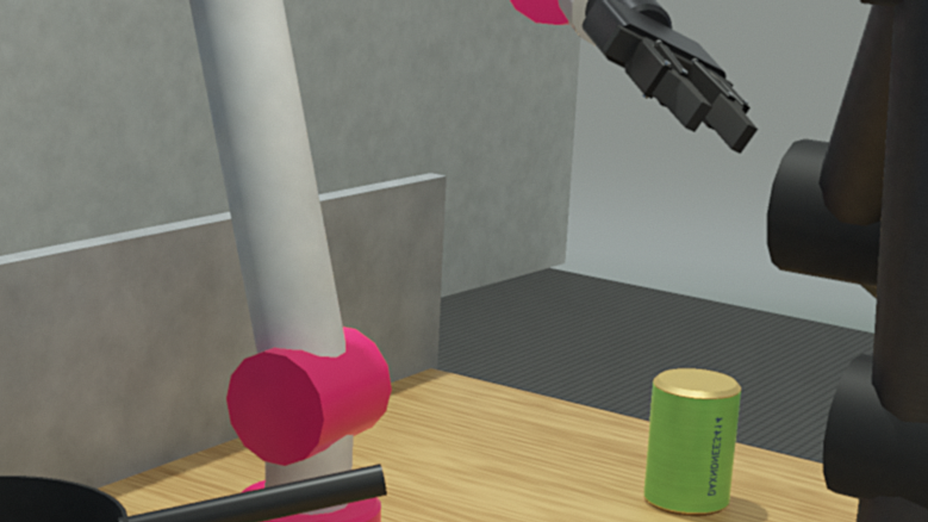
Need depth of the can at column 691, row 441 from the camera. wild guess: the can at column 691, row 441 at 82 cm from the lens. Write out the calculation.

Actual size ≈ 7.3 cm
Opposite edges: (648, 438), (734, 446)
Size in the image = √((734 - 648)² + (446 - 438)²) = 86 px
Focal length ≈ 1680 px
Distance = focal length · actual size / size in the image = 1680 · 7.3 / 86 = 142.6 cm
